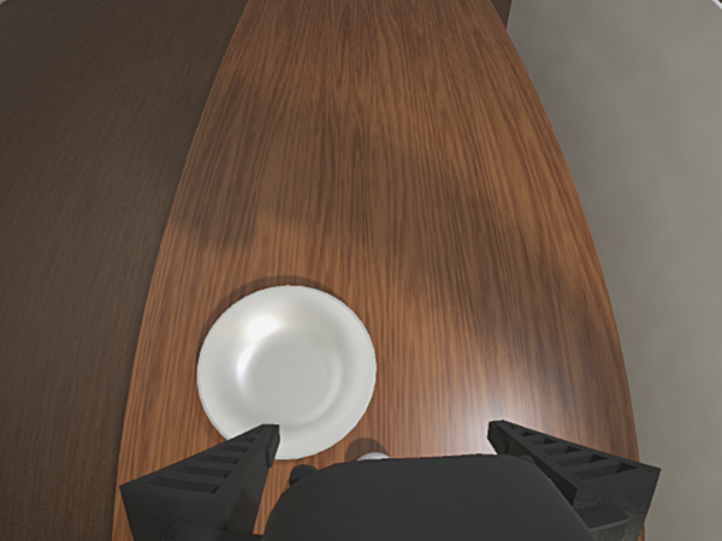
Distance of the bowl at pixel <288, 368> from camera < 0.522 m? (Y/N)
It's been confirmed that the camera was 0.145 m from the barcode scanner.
Y
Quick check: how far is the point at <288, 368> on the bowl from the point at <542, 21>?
~1.163 m
